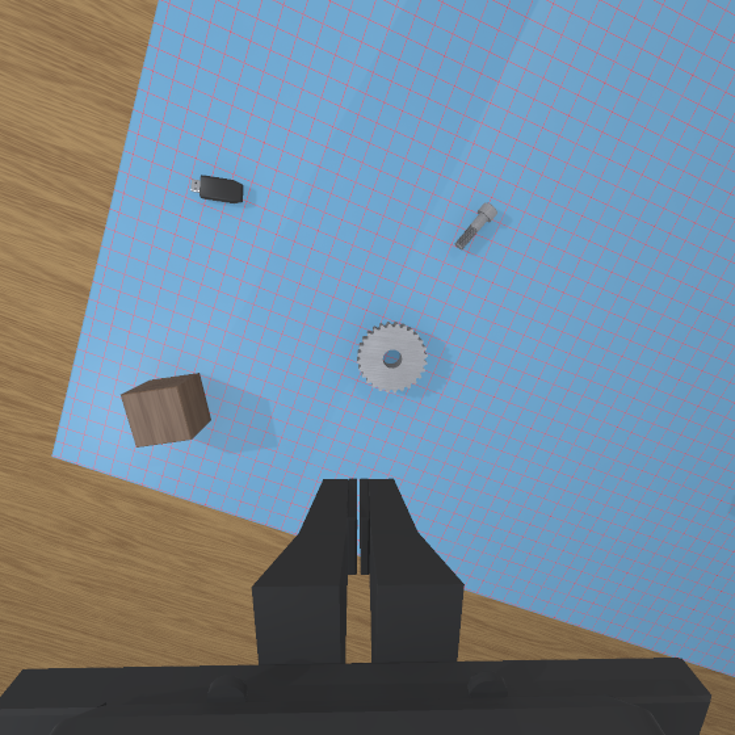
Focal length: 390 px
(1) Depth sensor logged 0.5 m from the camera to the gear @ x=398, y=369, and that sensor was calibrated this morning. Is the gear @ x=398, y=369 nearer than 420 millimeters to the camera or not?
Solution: nope
